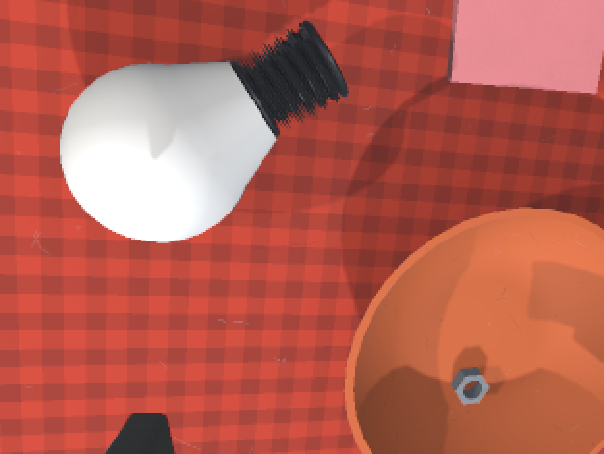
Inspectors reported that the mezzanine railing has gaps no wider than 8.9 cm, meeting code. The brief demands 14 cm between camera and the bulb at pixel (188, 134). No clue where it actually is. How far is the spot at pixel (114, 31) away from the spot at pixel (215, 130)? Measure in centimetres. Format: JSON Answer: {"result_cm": 5.7}
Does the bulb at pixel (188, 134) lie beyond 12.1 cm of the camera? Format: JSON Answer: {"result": true}
